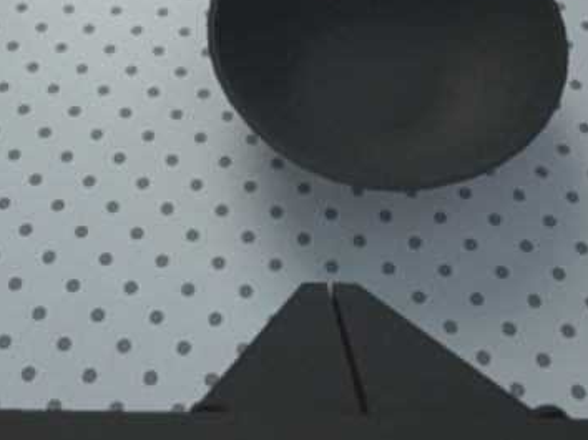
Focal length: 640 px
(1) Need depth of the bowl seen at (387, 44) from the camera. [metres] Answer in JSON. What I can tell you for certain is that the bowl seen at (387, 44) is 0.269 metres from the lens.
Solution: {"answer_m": 0.269}
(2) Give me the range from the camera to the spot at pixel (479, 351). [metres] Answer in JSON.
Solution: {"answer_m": 0.228}
